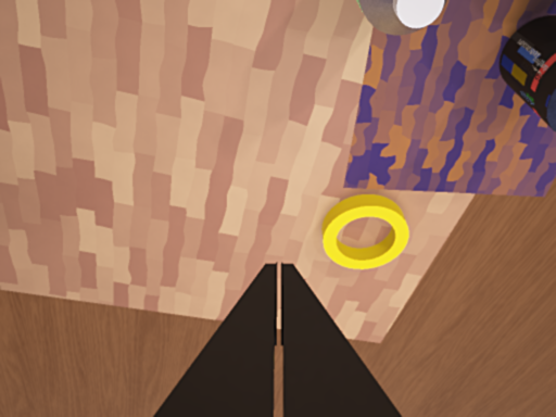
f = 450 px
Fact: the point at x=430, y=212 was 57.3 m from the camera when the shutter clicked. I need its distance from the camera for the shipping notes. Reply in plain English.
About 57.3 cm, going by the photo. Is 57.3 m a typo?
